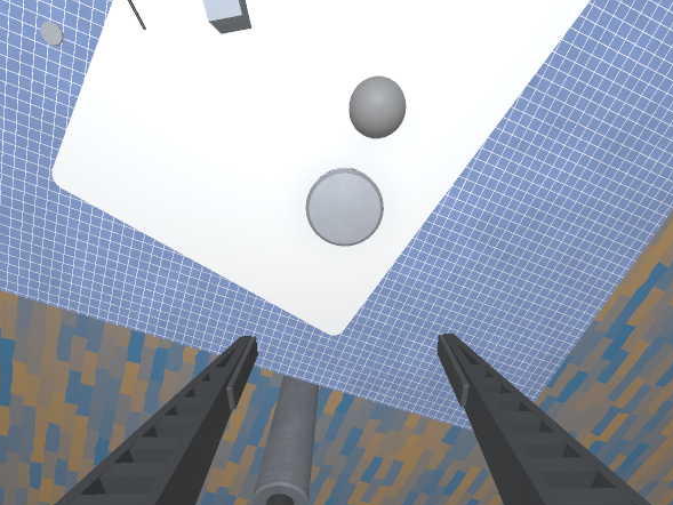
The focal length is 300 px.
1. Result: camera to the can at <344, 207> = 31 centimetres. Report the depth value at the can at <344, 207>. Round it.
Using the given value, 31 centimetres.
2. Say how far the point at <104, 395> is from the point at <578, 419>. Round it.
Straight line: 192 centimetres.
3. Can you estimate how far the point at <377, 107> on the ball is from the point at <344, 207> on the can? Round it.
It comes to 10 centimetres.
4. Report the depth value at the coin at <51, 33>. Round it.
The depth is 29 centimetres.
